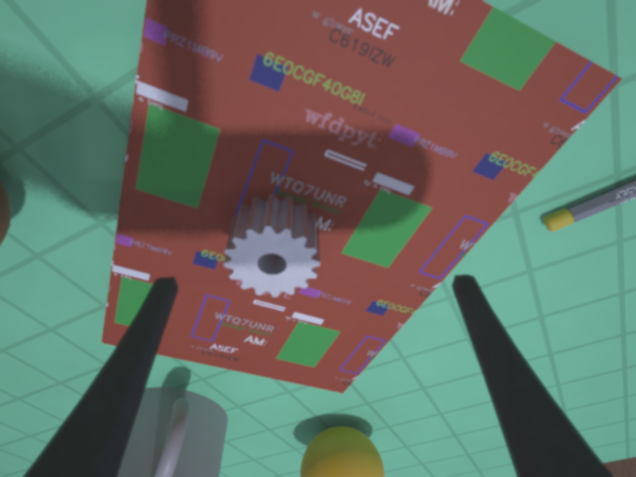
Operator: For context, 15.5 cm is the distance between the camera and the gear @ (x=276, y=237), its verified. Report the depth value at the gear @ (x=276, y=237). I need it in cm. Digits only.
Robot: 15.5
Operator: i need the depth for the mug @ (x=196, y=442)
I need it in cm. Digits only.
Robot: 27.4
